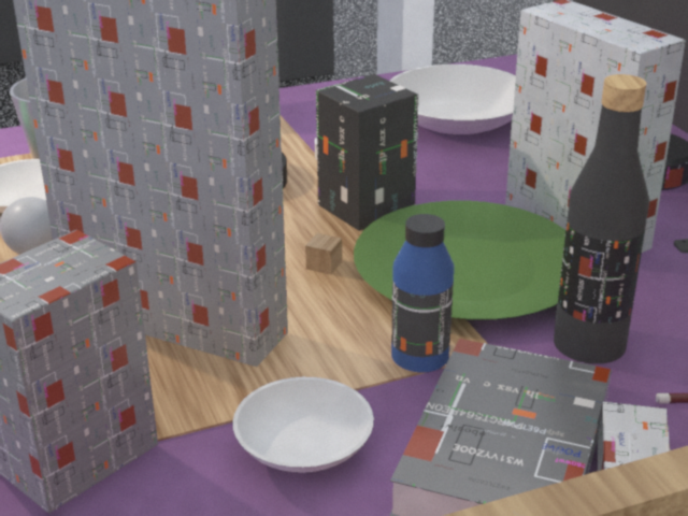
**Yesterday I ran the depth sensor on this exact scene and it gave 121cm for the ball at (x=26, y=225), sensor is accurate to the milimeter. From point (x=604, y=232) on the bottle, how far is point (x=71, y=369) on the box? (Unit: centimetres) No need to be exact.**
49cm.

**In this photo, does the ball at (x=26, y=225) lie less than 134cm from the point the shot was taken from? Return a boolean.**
True

